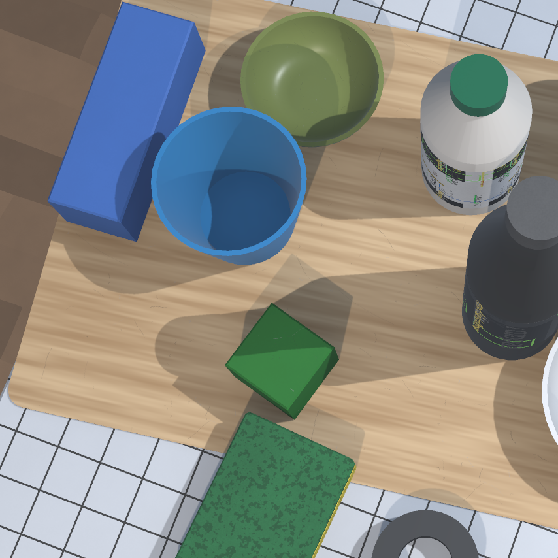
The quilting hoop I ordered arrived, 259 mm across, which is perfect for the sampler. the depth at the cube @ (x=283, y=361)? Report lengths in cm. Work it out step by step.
Physical size ≈ 5.2 cm
Edge pixels: (247, 334), (318, 386)
Size in the image = √((318 - 247)² + (386 - 334)²) = 88 px
Focal length ≈ 1410 px
Distance = focal length · physical size / size in the image = 1410 · 5.2 / 88 = 83.3 cm
